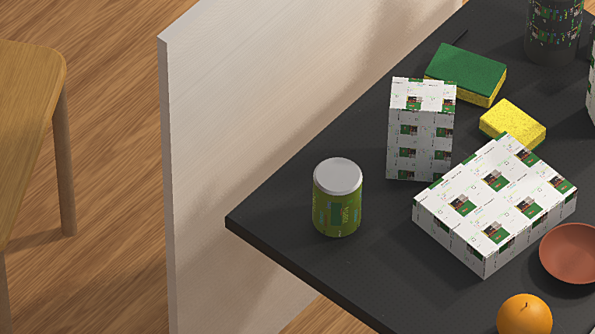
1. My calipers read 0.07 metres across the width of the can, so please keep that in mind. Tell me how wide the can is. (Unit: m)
0.07 metres
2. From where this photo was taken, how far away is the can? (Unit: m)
4.48 metres
